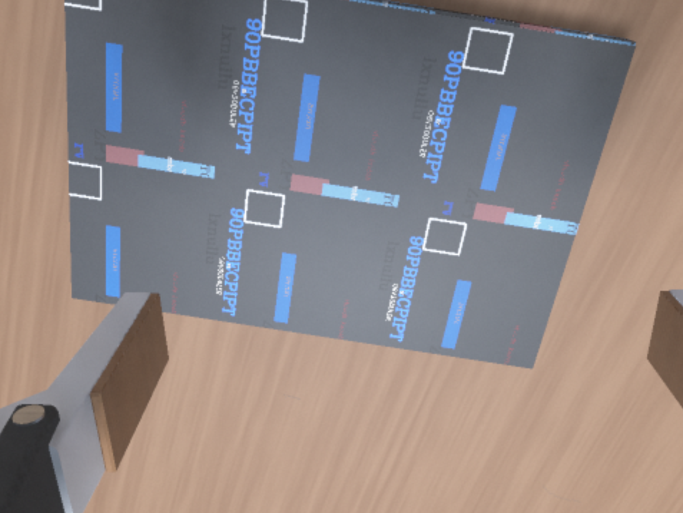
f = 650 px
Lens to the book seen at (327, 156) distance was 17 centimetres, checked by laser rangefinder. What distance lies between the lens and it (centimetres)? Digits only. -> 17
